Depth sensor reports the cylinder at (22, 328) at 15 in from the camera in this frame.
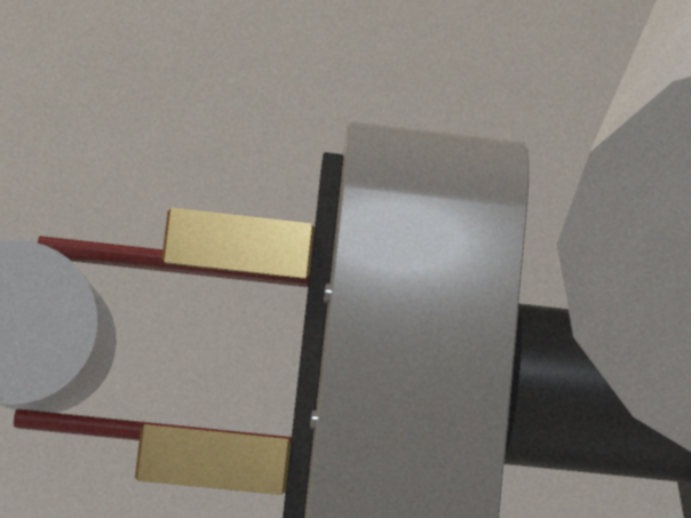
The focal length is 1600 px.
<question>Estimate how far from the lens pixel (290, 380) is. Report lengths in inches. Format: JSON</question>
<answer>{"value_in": 23.6}</answer>
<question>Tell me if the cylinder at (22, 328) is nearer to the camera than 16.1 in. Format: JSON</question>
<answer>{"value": true}</answer>
